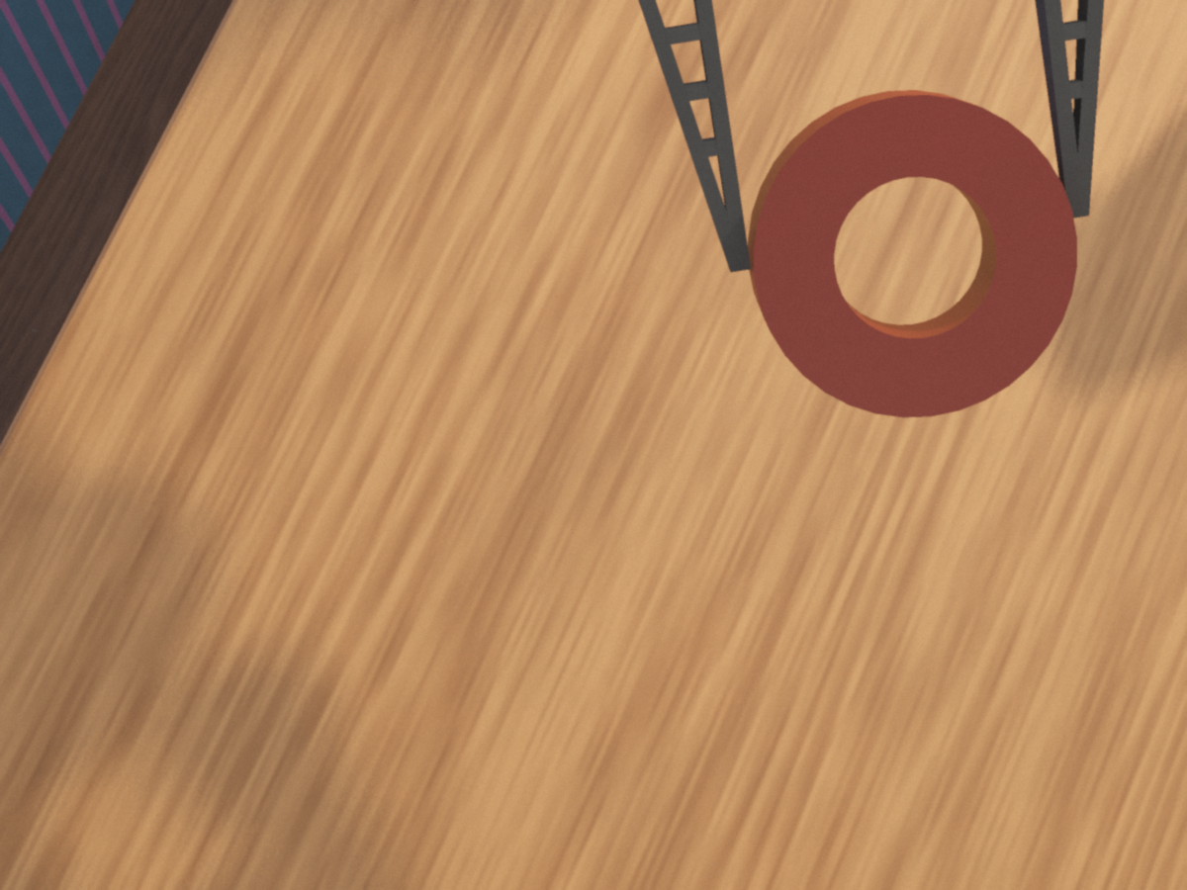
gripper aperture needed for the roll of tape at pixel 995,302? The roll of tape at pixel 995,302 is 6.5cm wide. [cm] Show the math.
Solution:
Physical size = 6.5 cm (given)
So the width is 6.5 cm.
